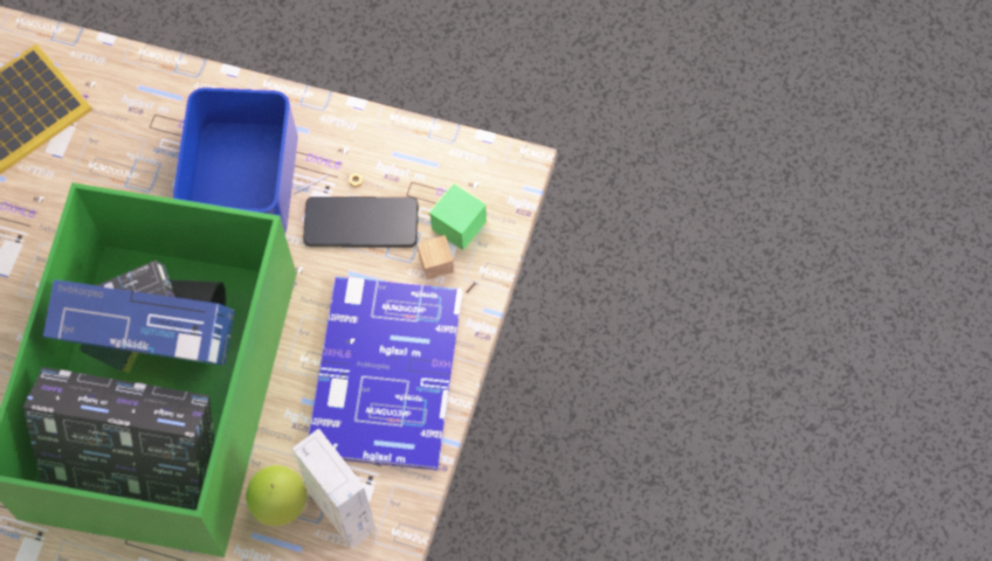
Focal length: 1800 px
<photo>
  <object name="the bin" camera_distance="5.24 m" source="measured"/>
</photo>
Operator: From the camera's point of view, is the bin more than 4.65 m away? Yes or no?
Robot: Yes.
